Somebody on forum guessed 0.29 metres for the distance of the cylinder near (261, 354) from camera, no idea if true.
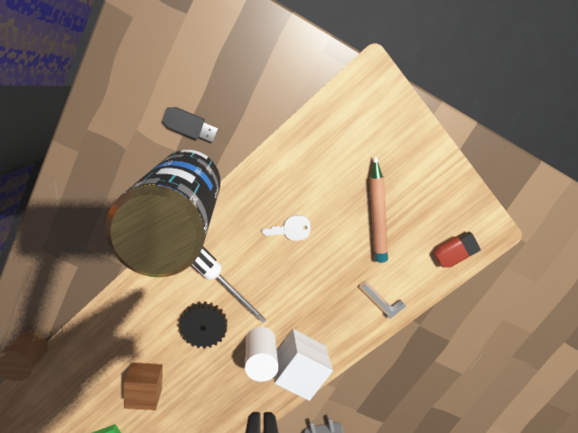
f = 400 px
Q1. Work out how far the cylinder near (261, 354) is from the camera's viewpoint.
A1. 0.347 metres

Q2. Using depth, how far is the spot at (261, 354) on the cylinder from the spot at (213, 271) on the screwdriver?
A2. 0.083 metres

